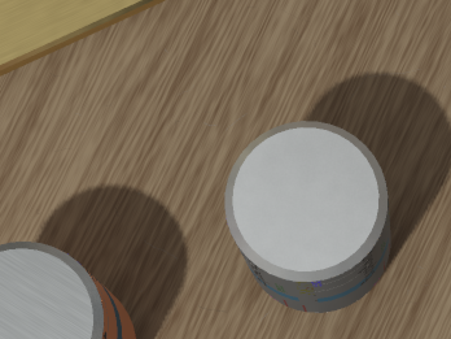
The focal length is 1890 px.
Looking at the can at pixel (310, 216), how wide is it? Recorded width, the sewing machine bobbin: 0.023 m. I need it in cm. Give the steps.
Depth ≈ 85.3 cm
Edge pixels: (241, 251), (384, 180)
Apparent span = sqrt((384 - 241)^2 + (251 - 180)^2) = 160 px
Actual span = depth * apparent span / focal length = 85.3 * 160 / 1890 = 7.2 cm
